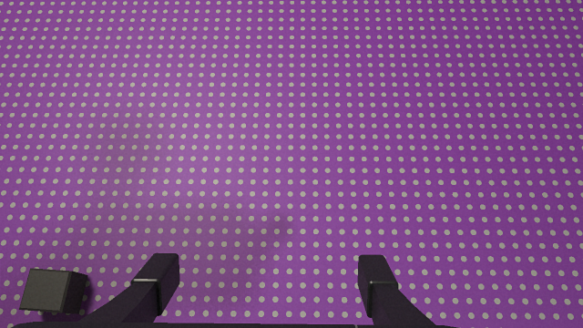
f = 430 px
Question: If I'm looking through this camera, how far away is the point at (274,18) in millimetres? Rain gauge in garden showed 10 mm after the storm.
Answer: roughly 327 mm

